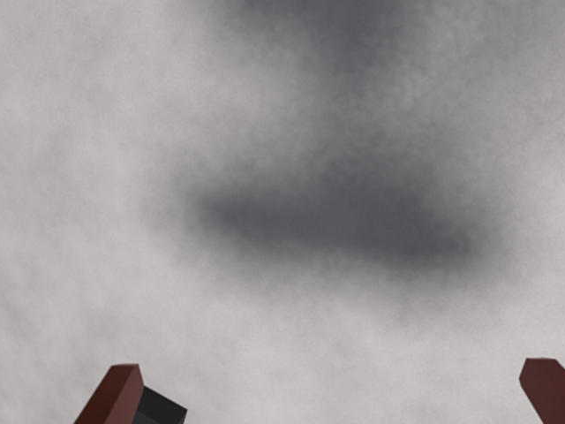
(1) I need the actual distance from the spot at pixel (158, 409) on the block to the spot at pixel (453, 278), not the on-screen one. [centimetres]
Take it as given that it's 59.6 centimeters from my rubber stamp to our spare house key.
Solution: 18.4 cm.
